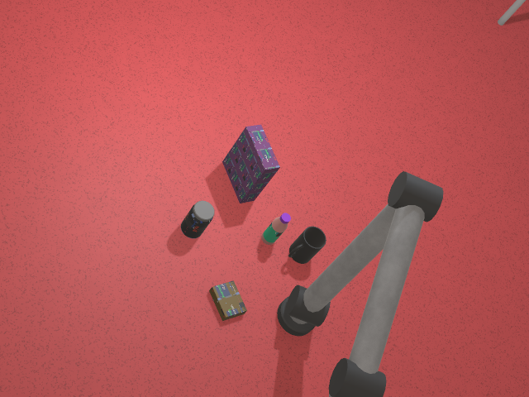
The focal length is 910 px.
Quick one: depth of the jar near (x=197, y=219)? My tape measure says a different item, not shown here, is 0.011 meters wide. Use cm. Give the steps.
Physical size ≈ 6.4 cm
Endpoints: (188, 213), (207, 226)
Size in the image = √((207 - 188)² + (226 - 213)²) = 23 px
Distance from the camera = focal length × physical size / size in the image = 910 × 6.4 / 23 = 253.2 cm
